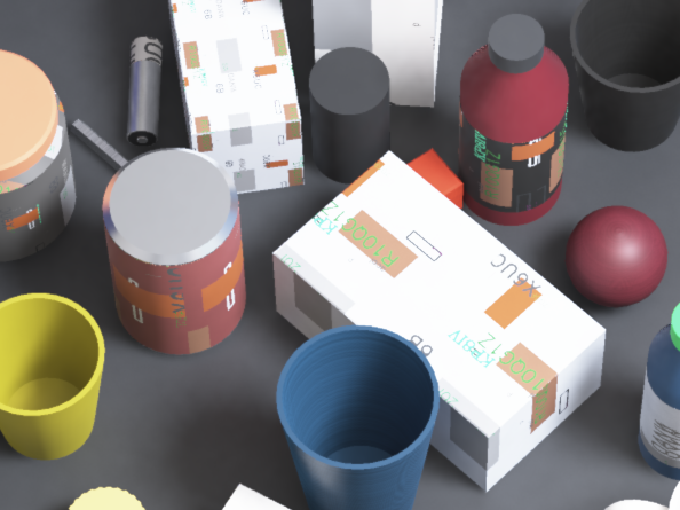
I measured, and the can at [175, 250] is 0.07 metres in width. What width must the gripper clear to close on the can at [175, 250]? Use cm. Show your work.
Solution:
Physical size = 7.0 cm (your figure)
No estimate is needed, so the answer is 7.0 cm.
